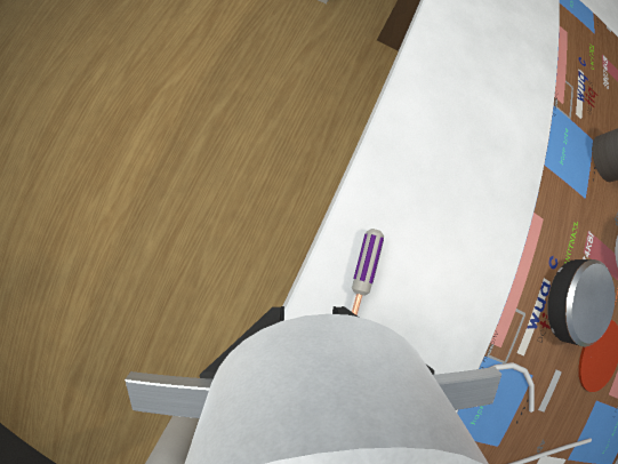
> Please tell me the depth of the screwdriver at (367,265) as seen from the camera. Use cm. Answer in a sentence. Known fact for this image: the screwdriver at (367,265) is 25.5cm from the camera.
The depth is 25.5cm.
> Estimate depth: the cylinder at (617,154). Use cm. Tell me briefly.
27.8cm.
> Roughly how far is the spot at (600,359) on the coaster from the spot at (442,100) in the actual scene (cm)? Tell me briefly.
Straight line: 33.9cm.
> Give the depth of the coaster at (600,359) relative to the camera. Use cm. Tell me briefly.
29.4cm from the camera.
